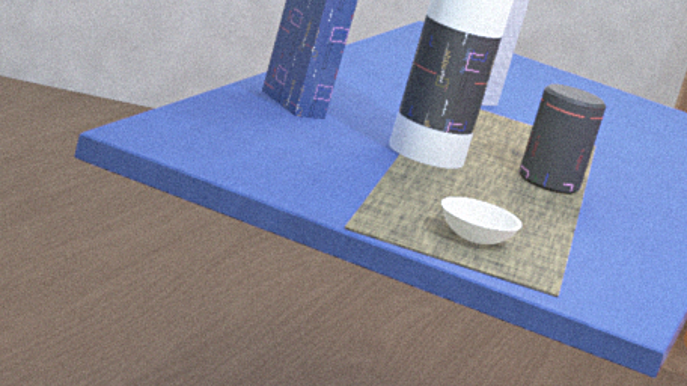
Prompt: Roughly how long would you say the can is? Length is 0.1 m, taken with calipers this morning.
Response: 0.1 m

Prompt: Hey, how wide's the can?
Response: approximately 0.06 m

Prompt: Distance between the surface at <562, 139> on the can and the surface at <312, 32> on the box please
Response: approximately 0.25 m

